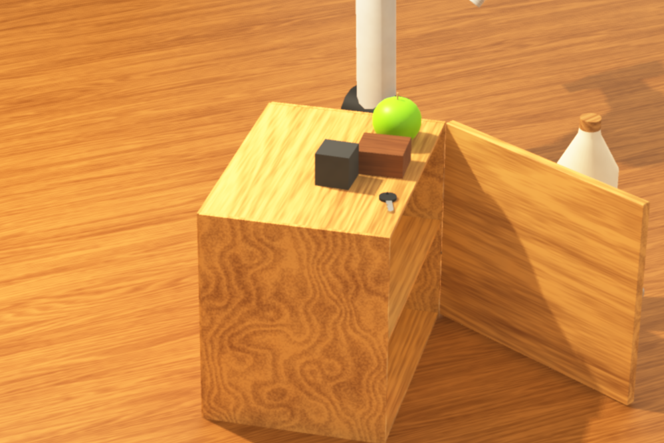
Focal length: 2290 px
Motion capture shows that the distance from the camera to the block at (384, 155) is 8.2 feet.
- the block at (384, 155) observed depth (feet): 8.2
